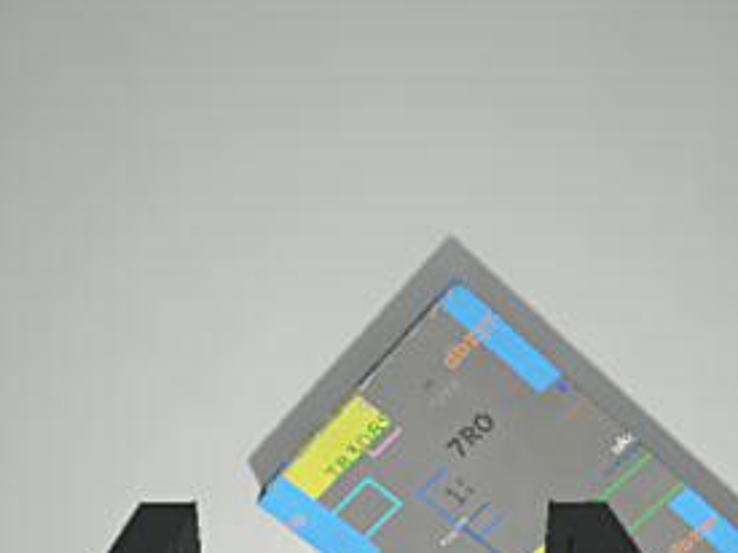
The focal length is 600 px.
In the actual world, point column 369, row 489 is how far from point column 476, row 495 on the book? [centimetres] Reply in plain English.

The 3D distance between point column 476, row 495 on the book and point column 369, row 489 comes to 5.5 cm.

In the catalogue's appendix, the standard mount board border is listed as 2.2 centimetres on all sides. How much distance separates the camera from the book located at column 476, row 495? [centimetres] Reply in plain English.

The camera depth at the book located at column 476, row 495 is 30.1 cm.

